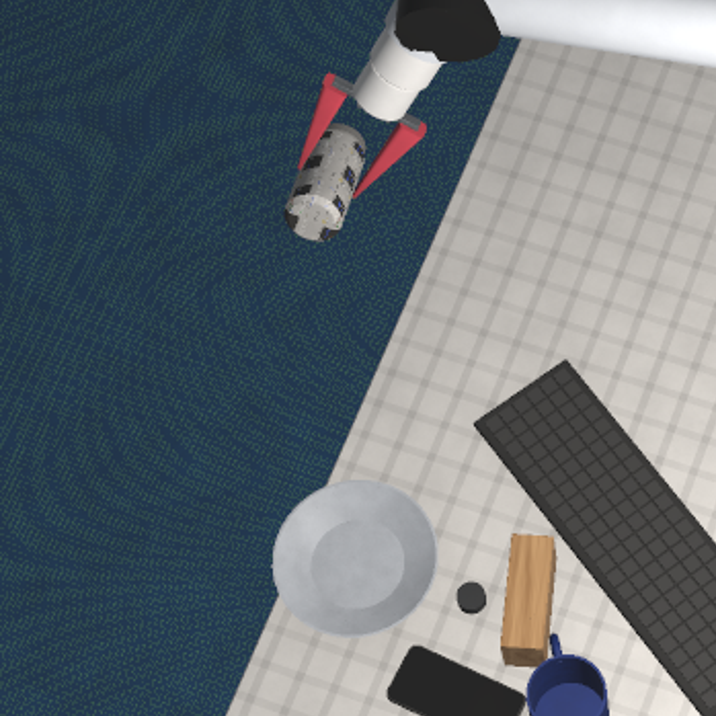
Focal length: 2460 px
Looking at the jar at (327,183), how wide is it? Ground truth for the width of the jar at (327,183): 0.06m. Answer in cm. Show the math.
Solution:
Physical size: about 6.0 cm (given)
No estimate is needed, so the answer is 6.0 cm.
